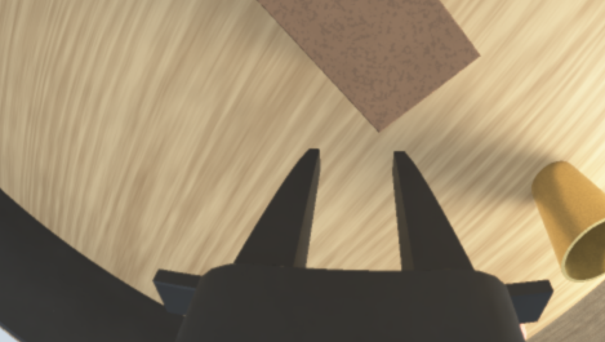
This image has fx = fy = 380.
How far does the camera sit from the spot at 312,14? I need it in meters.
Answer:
0.167 m
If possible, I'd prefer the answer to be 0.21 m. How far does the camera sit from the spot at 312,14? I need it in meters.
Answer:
0.167 m
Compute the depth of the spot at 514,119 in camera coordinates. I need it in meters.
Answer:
0.268 m
